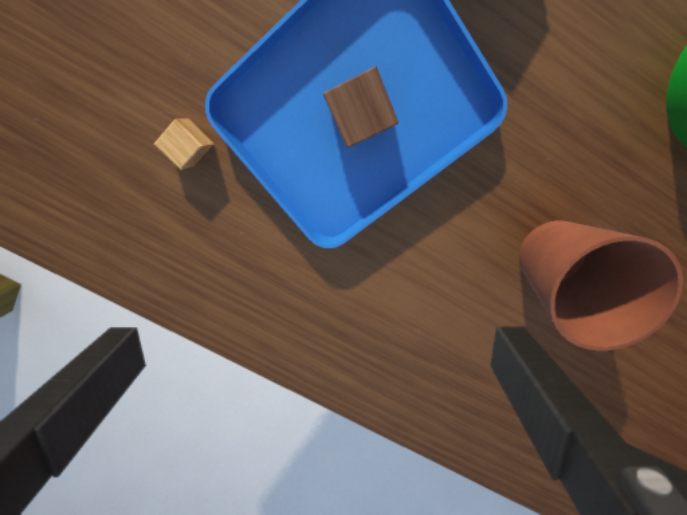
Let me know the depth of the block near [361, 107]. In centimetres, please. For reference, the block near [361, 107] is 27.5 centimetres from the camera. 27.5
